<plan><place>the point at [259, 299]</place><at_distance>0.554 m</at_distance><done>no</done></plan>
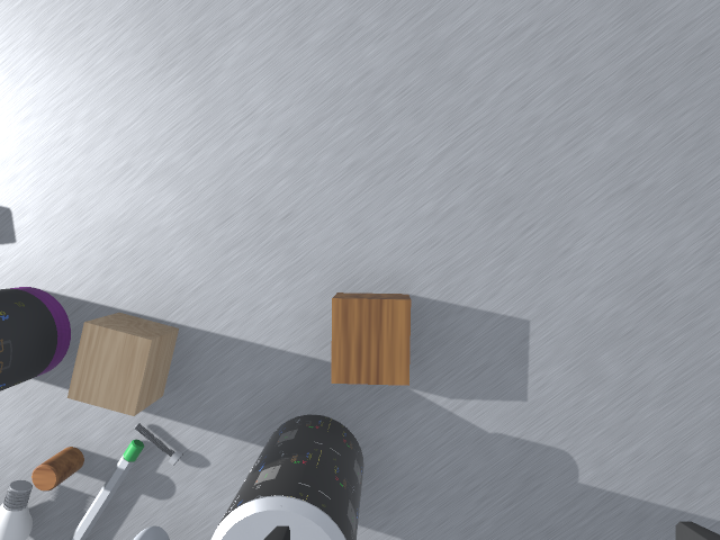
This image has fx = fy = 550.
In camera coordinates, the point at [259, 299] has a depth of 0.357 m.
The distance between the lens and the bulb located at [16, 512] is 0.353 m.
